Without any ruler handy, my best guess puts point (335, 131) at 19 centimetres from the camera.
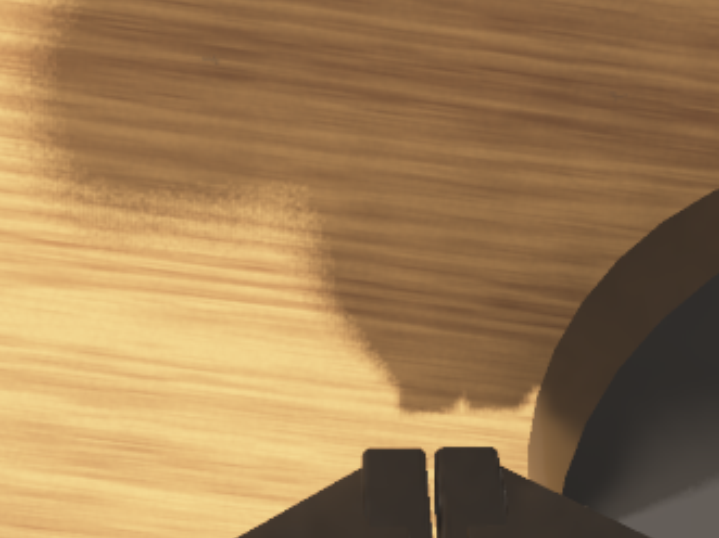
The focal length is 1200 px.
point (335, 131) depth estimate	13 centimetres.
